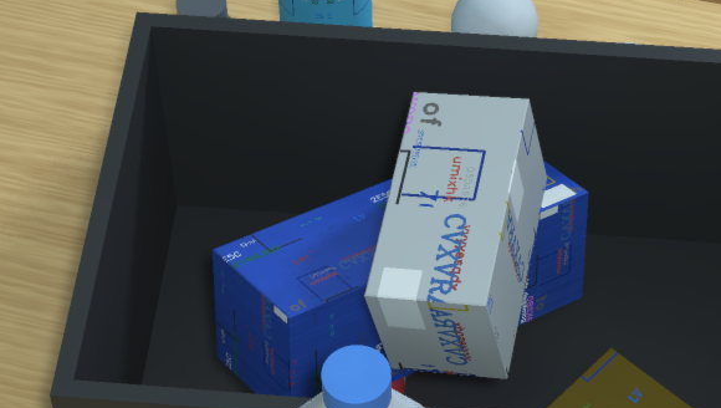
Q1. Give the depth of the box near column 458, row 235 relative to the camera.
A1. 45.3 inches

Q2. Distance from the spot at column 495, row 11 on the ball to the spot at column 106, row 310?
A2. 14.4 inches

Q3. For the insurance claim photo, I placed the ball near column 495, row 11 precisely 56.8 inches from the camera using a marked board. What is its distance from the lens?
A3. 56.8 inches

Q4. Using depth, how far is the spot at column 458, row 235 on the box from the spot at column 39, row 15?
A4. 18.9 inches

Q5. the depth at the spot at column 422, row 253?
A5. 45.2 inches

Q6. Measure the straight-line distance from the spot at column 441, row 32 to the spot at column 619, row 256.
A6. 8 inches

